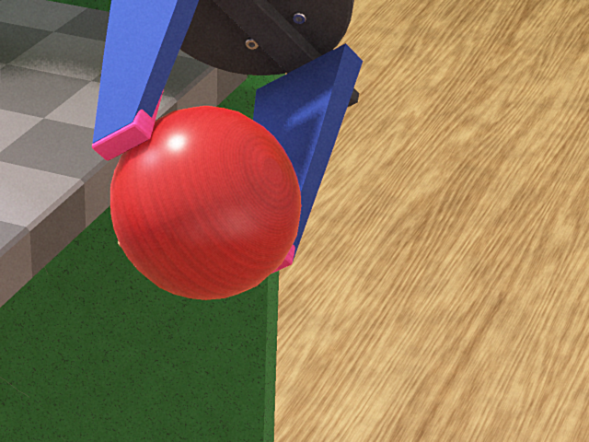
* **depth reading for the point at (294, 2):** 587 mm.
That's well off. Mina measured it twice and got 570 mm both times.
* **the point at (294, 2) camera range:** 570 mm.
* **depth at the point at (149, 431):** 1155 mm.
